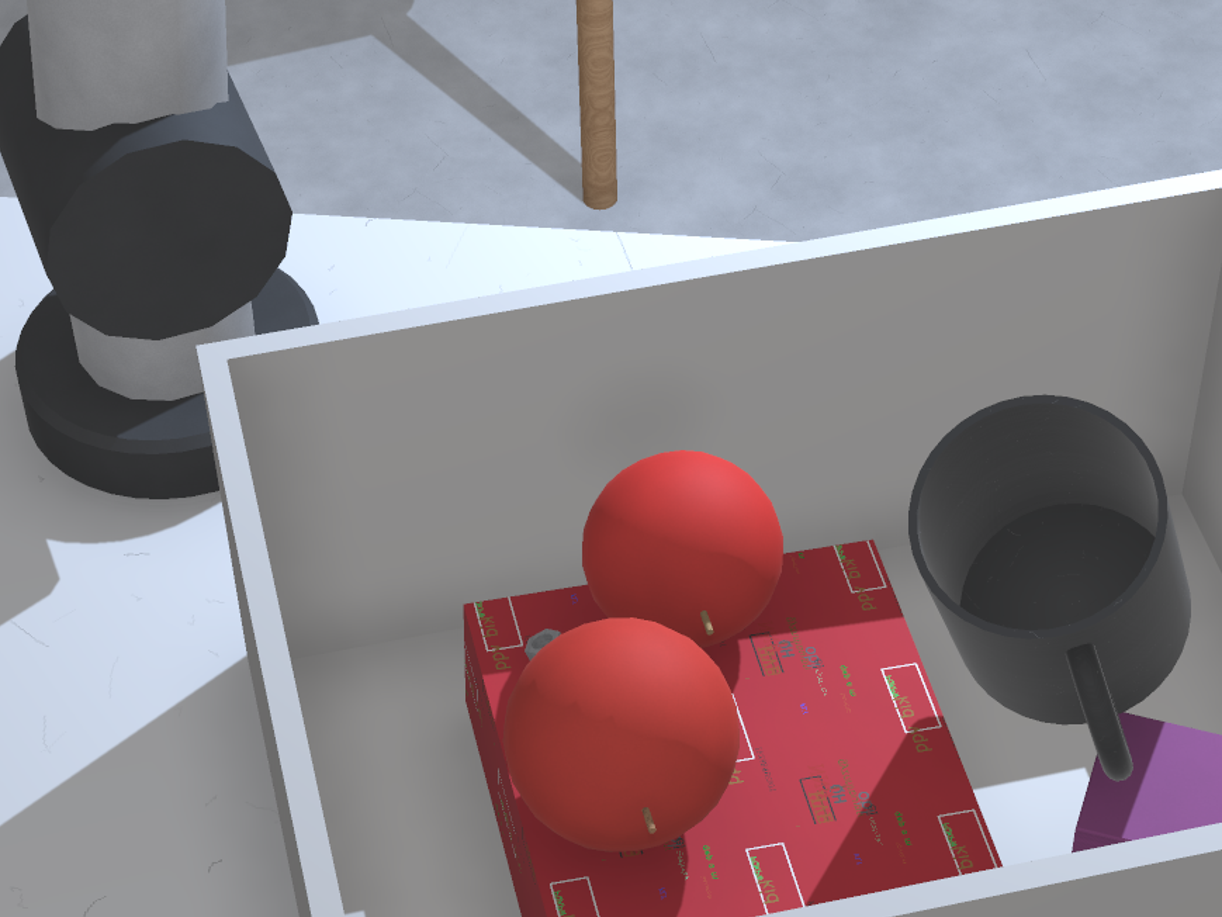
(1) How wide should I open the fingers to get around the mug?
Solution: 84 mm
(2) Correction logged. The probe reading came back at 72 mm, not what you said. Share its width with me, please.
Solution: 72 mm
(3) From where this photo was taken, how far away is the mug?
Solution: 939 mm
